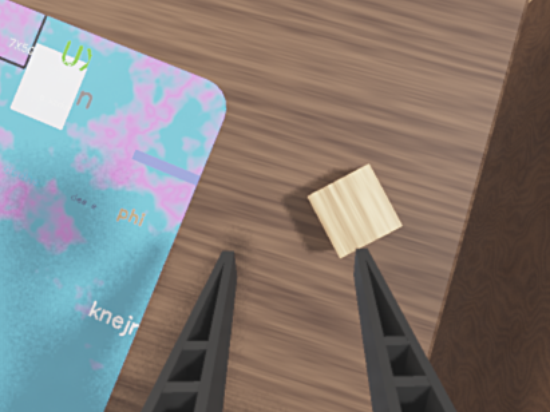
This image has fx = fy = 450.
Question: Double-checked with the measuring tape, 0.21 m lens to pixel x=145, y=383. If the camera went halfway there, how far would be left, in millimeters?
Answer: That would be 105 mm.

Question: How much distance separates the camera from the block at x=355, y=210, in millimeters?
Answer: It's 170 mm away.

